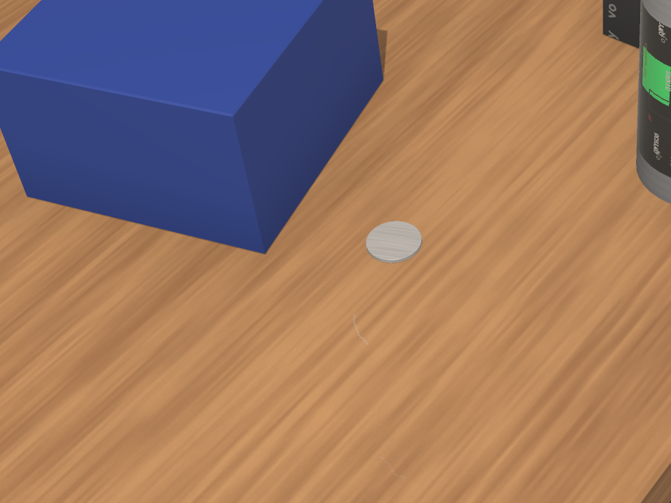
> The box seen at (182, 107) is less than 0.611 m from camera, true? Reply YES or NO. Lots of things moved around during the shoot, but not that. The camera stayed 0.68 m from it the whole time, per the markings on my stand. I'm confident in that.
NO
